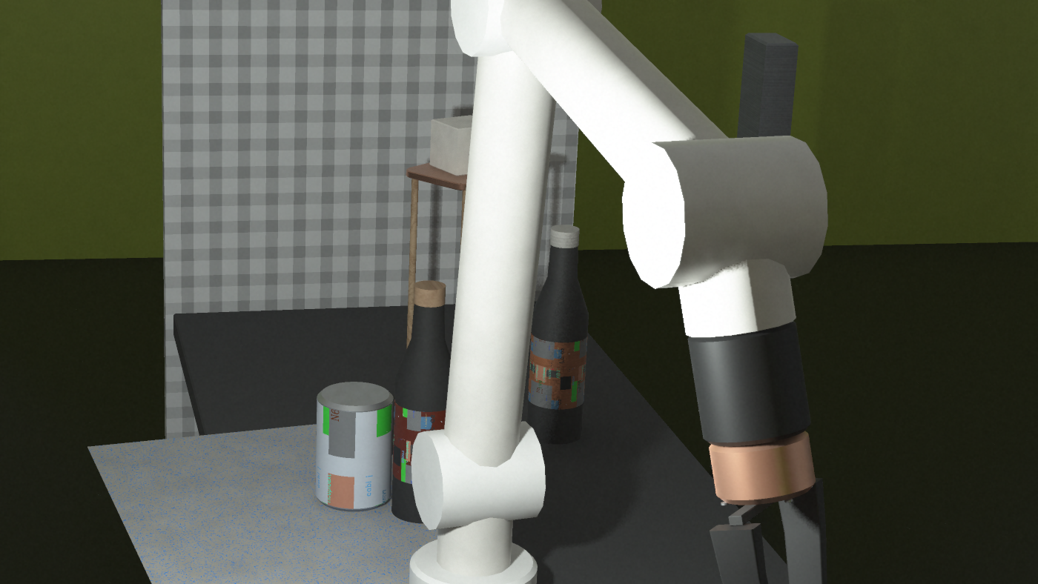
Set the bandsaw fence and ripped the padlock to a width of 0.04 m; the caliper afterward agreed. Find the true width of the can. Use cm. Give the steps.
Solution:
Depth ~ 189.4 cm
Edge pixels: (316, 446), (391, 447)
Apparent size = sqrt((391 - 316)**2 + (447 - 446)**2) = 75 px
Focal length ~ 1960 px
True size = depth * apparent size / focal length = 189.4 * 75 / 1960 = 7.2 cm
